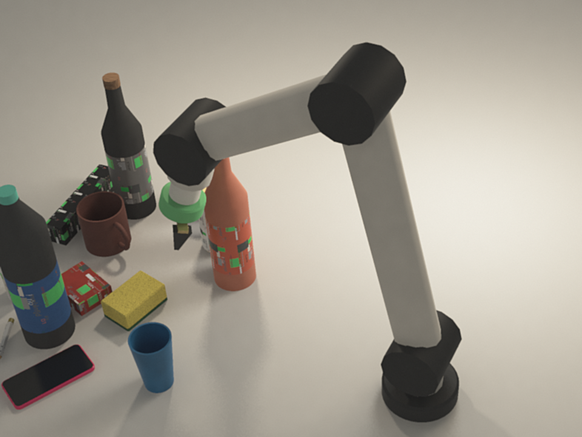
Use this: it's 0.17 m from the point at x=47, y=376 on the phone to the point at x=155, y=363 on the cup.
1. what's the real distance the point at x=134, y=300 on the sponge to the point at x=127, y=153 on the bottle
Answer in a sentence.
I get 0.23 m.
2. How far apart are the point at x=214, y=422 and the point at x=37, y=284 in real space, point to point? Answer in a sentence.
I get 0.29 m.
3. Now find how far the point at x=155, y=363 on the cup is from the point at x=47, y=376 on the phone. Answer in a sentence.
That's given as 0.17 m.
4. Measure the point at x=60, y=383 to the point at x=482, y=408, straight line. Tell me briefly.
0.55 m
